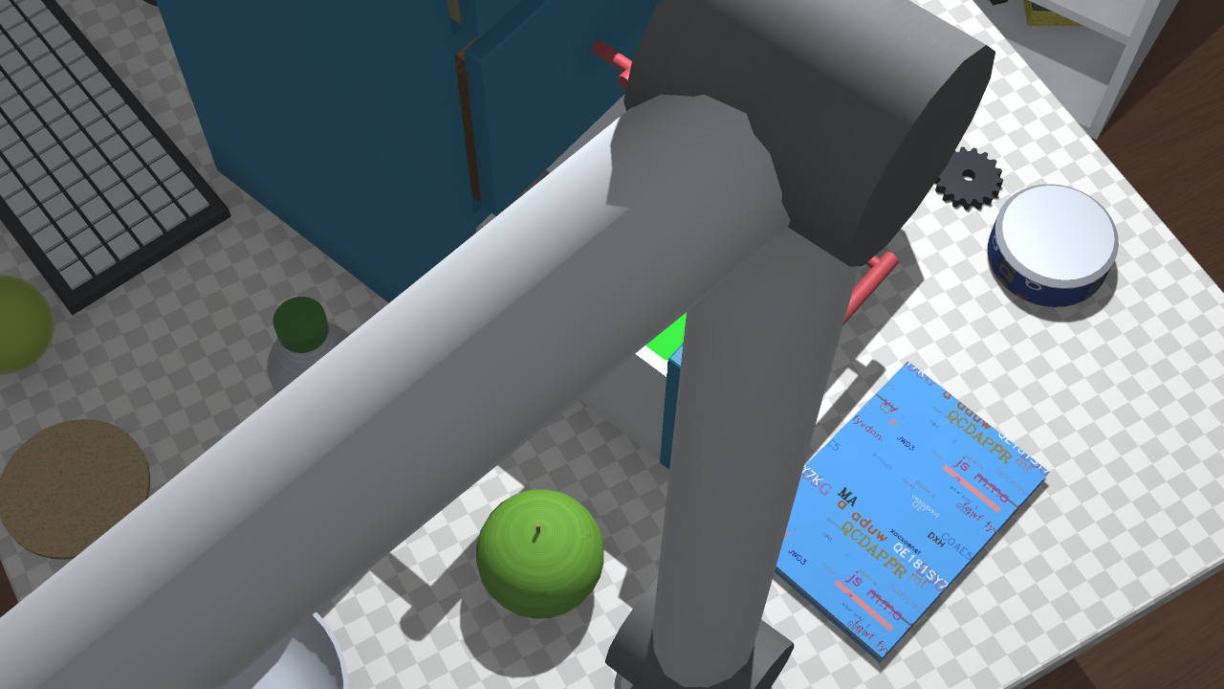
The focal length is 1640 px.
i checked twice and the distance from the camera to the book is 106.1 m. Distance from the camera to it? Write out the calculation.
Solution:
106.1 m can't be right, so I'll go by the picture.
True size ~ 11.9 cm
Edges: (826, 444), (964, 569)
Size in the image = sqrt((964 - 826)**2 + (569 - 444)**2) = 186 px
Depth = focal length * true size / size in the image = 1640 * 11.9 / 186 = 104.9 cm
